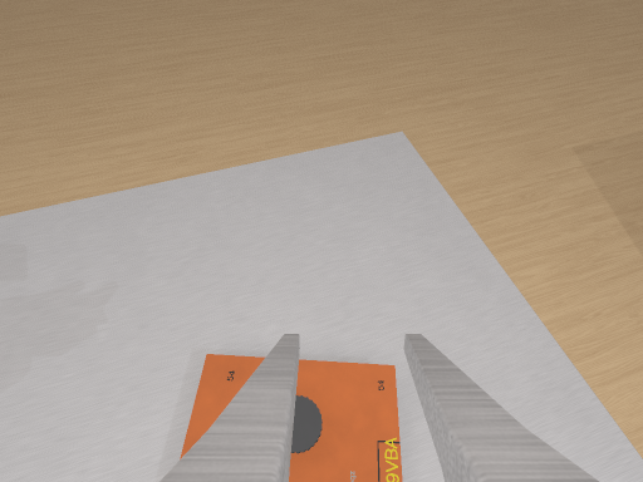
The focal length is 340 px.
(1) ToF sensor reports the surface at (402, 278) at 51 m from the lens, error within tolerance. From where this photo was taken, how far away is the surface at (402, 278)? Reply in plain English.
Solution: Roughly 50.9 cm. The 51 m figure must have the wrong number or unit.
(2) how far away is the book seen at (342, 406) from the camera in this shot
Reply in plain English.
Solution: Close to 37.5 cm.
